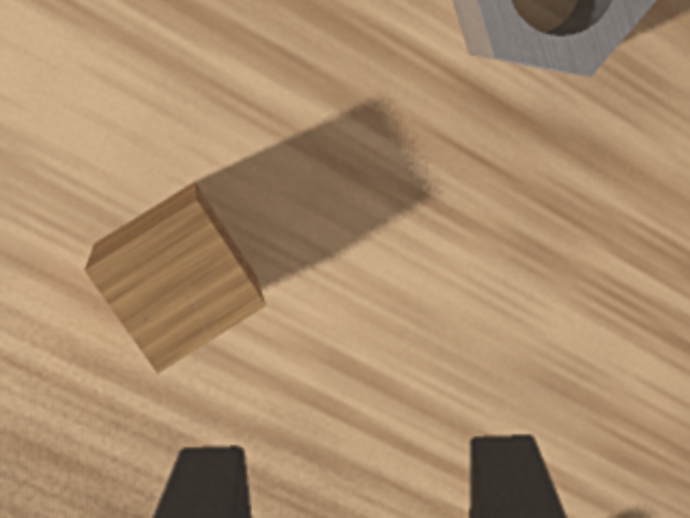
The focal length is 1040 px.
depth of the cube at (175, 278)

21.1 centimetres

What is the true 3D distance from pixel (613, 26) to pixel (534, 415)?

9.8 centimetres

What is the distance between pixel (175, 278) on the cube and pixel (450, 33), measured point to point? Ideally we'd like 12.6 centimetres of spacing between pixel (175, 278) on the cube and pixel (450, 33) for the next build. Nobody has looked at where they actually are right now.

8.4 centimetres

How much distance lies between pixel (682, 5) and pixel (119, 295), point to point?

14.6 centimetres

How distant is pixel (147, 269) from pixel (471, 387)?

8.9 centimetres

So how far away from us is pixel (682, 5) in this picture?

24.2 centimetres

